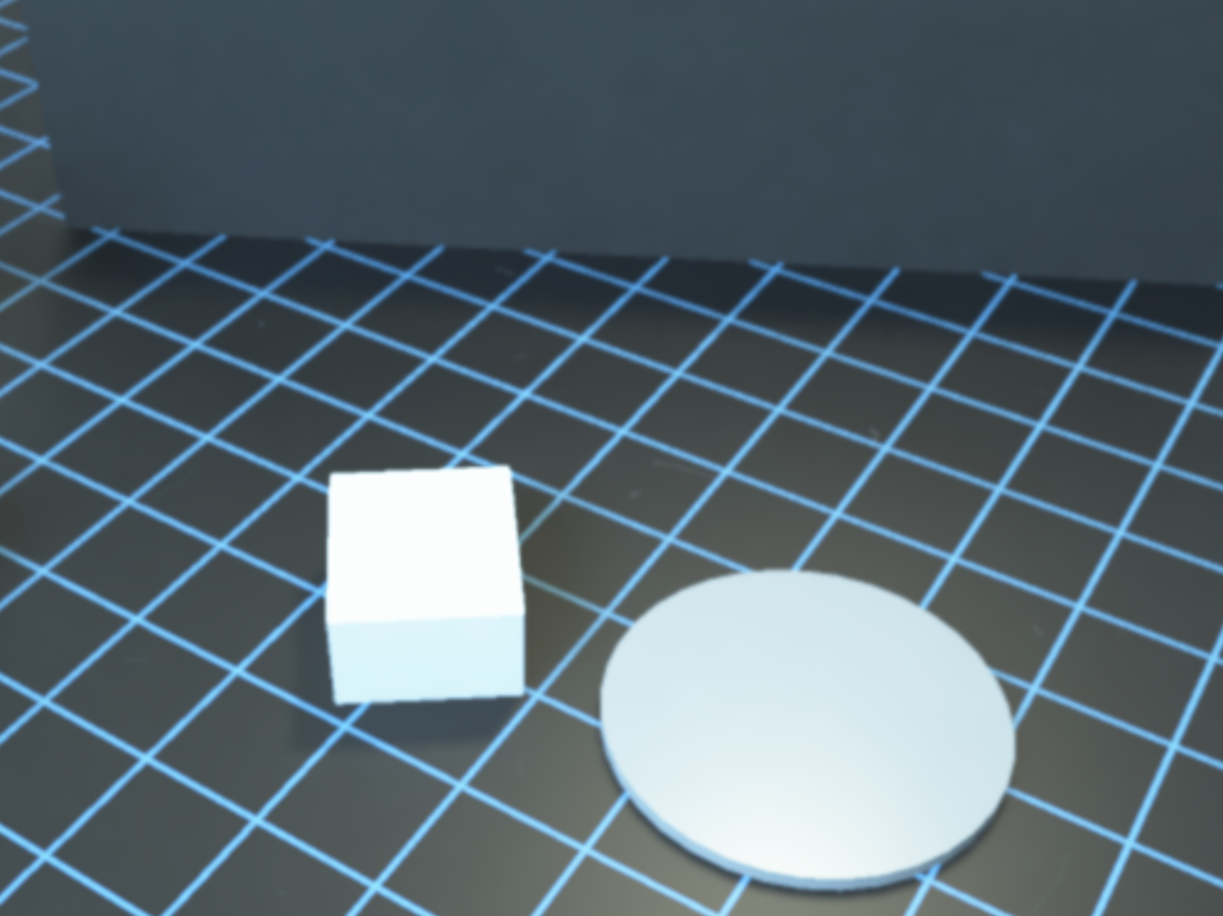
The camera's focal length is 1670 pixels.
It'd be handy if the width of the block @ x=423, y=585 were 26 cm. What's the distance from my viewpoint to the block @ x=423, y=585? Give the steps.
Real size: about 4.5 cm
Edge pixels: (331, 589), (520, 581)
Size in pixels = sqrt((520 - 331)^2 + (589 - 581)^2) = 189 px
Distance from the camera = focal length * real size / size in pixels = 1670 * 4.5 / 189 = 39.8 cm
